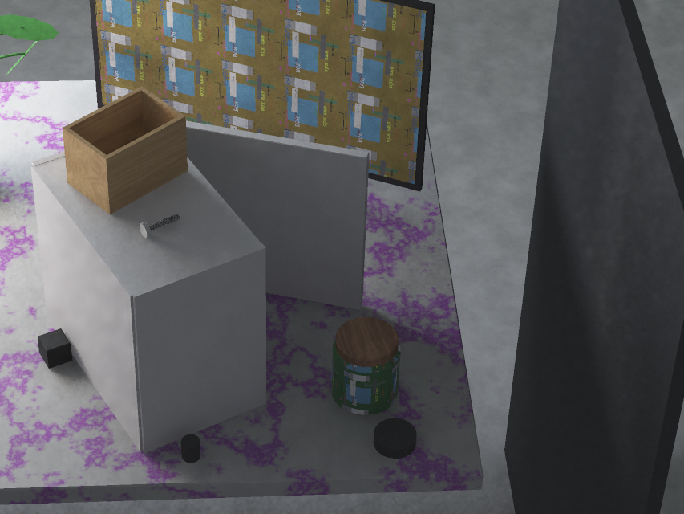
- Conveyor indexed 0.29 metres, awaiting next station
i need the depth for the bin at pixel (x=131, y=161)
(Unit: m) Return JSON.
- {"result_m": 2.28}
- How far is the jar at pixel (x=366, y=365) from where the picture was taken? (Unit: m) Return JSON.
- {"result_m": 2.37}
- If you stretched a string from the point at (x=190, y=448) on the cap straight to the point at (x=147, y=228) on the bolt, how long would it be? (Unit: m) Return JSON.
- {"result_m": 0.29}
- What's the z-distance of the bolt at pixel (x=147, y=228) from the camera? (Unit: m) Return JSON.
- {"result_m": 2.26}
